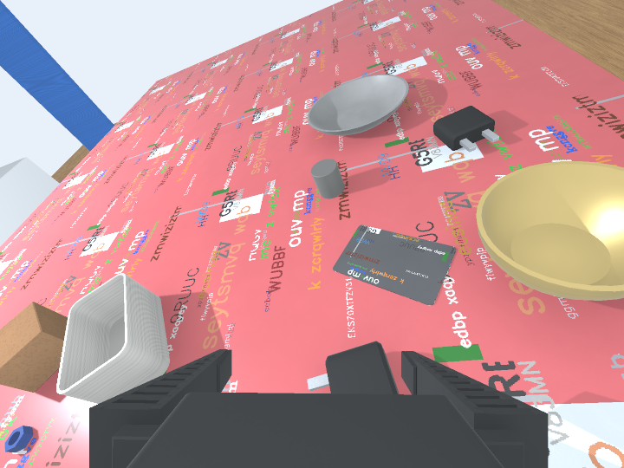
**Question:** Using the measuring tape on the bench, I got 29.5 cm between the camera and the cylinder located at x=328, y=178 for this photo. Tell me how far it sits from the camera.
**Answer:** 29.5 cm

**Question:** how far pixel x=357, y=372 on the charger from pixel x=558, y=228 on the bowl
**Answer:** About 17.2 cm

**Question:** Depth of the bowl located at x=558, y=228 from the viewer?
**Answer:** About 20.4 cm

